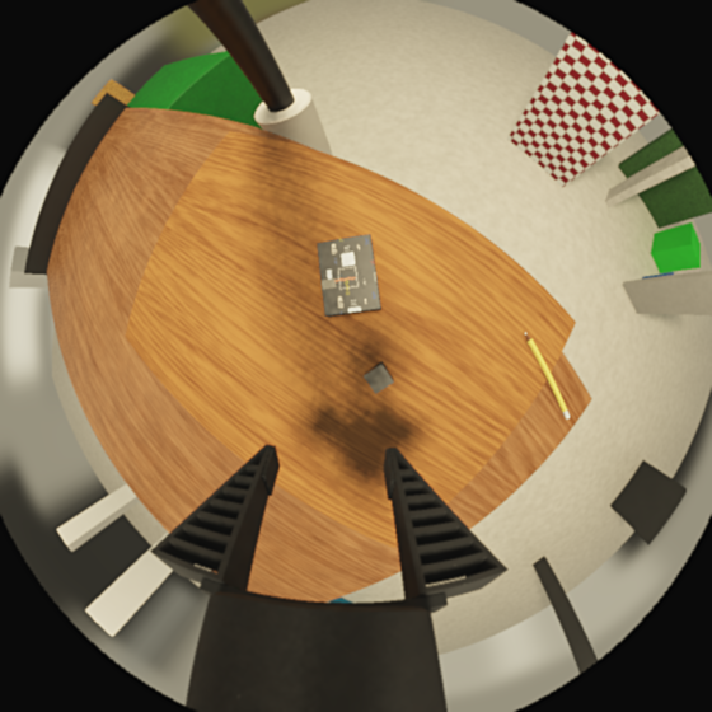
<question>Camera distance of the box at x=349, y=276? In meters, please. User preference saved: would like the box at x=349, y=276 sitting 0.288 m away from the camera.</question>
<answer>0.225 m</answer>
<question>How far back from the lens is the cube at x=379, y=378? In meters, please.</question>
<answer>0.233 m</answer>
